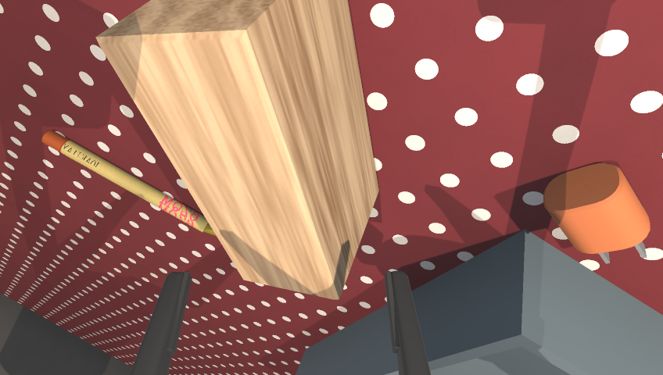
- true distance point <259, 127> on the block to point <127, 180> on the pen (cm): 20.1
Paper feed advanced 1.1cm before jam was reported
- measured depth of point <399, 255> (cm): 23.8
